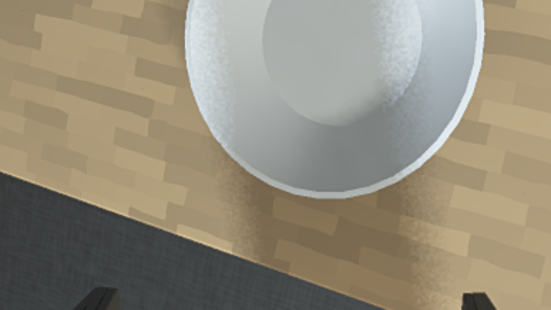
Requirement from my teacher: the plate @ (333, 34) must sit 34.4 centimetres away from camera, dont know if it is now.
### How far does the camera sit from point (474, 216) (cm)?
32.8 centimetres.

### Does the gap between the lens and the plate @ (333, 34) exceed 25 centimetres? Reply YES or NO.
YES.

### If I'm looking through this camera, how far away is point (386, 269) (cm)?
35 centimetres.

